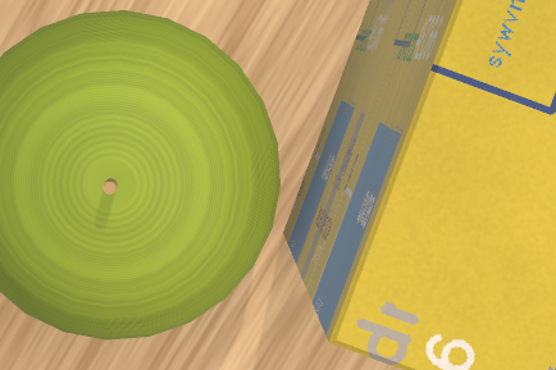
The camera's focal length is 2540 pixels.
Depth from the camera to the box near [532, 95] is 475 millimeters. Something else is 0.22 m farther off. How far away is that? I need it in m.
0.695 m.

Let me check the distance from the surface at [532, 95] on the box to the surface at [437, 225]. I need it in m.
0.03 m.

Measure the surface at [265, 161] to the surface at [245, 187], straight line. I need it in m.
0.012 m.

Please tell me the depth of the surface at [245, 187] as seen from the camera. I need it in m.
0.649 m.

